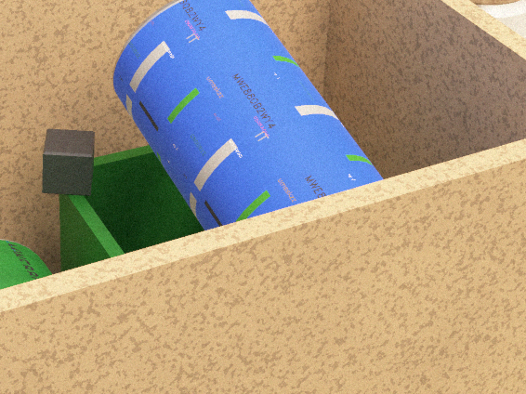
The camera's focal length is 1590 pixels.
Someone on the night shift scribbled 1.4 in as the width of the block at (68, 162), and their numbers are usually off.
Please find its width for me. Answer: Close to 0.8 in.
